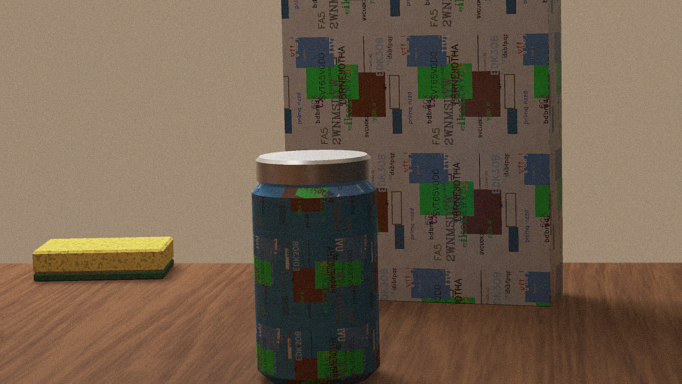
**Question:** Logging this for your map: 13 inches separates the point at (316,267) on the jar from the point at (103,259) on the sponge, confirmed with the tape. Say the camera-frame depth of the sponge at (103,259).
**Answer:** 38.9 inches

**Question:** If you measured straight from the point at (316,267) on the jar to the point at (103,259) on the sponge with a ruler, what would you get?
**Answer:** 13 inches

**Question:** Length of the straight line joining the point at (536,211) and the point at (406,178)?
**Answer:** 3 inches

